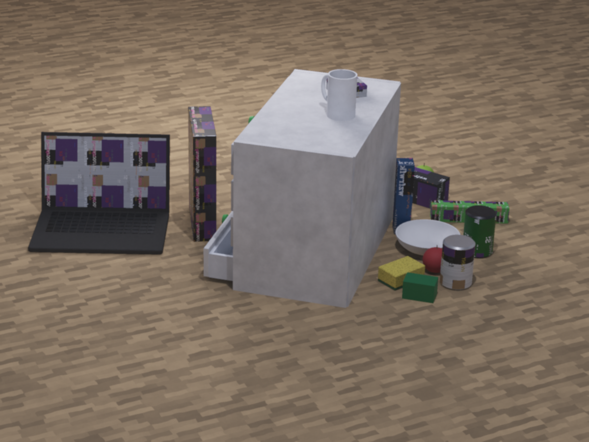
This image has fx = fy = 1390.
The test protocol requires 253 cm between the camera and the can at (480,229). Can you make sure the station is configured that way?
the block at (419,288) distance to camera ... 313 cm
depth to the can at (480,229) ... 331 cm
